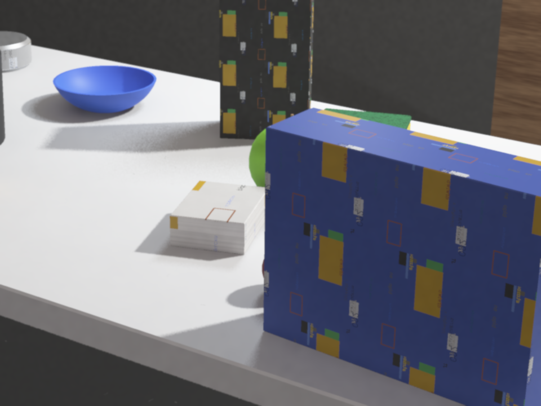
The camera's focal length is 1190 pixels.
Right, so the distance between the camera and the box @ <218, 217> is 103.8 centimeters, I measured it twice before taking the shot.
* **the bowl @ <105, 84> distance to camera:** 145.4 centimeters
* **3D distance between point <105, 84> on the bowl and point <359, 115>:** 34.8 centimeters
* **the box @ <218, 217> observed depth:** 103.8 centimeters
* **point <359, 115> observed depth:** 128.2 centimeters
